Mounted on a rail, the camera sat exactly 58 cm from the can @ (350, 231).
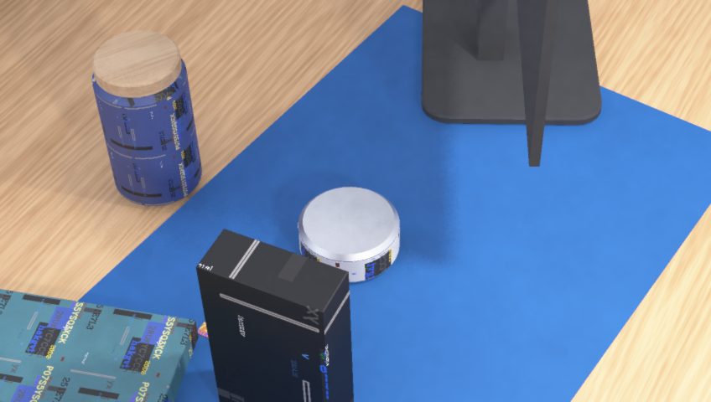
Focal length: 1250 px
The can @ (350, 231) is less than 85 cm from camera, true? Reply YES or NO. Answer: YES
